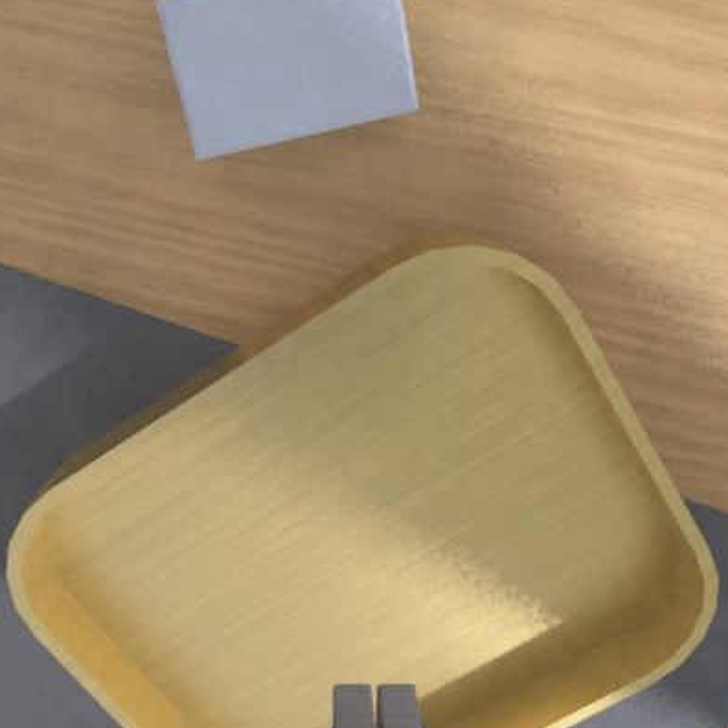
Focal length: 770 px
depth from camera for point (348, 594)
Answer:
approximately 24cm
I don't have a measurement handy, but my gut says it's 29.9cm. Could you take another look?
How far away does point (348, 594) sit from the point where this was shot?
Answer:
approximately 24cm
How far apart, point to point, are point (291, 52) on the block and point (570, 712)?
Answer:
approximately 20.3cm
